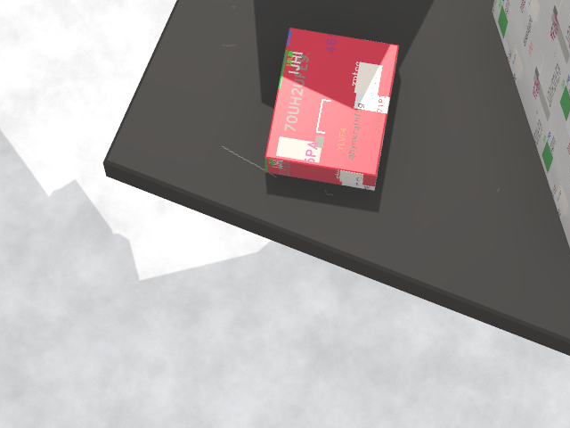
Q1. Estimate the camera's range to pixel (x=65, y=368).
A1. The camera is separated from pixel (x=65, y=368) by 218.3 centimetres.

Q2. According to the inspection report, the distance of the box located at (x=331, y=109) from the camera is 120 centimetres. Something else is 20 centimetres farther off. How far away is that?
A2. That comes to 140 centimetres.

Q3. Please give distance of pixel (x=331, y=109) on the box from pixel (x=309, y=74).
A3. A string stretched from pixel (x=331, y=109) on the box to pixel (x=309, y=74) would measure 2.4 centimetres.

